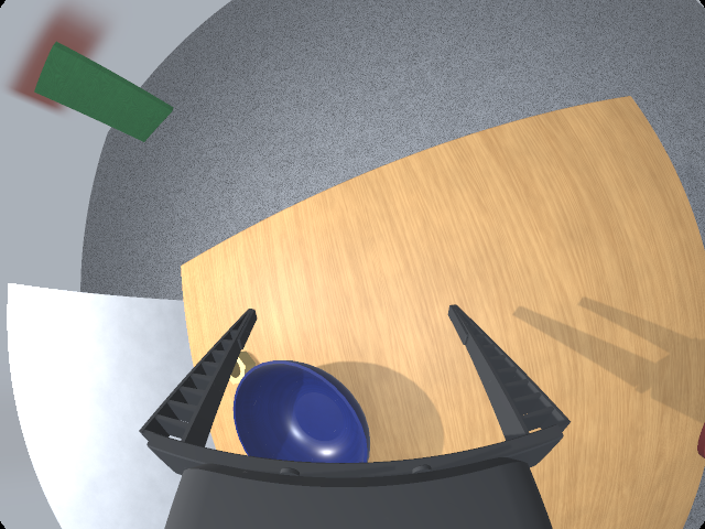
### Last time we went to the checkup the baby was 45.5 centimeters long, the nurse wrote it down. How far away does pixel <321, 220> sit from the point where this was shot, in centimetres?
30.6

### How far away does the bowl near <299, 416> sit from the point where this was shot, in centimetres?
28

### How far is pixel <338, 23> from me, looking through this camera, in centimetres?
125.8

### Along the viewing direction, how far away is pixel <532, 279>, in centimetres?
21.4

